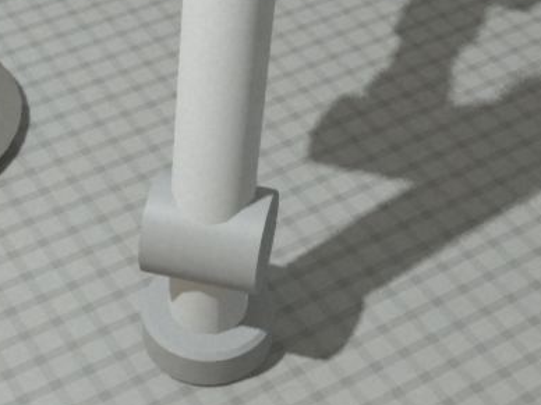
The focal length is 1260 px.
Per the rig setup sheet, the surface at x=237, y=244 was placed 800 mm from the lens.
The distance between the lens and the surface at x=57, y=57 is 1129 mm.
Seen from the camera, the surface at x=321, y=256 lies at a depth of 976 mm.
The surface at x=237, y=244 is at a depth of 800 mm.
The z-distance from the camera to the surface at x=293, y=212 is 1008 mm.
